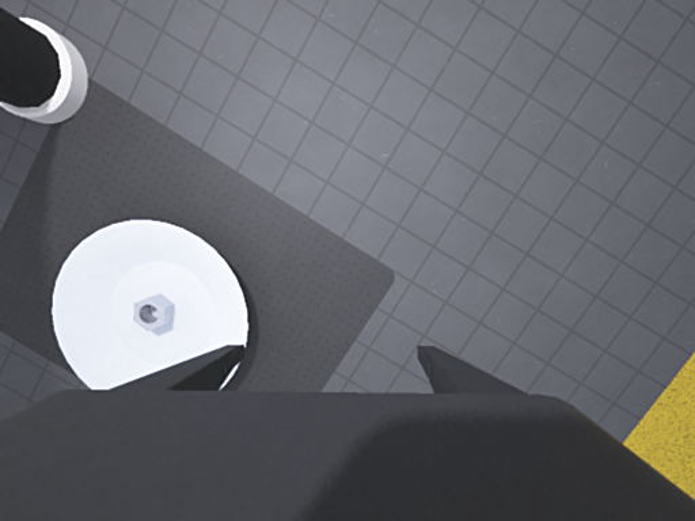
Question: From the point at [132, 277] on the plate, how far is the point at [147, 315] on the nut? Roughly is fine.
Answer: 2 in

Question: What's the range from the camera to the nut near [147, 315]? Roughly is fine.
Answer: 12 in

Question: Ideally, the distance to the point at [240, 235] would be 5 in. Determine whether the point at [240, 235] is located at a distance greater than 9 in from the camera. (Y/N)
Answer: Y

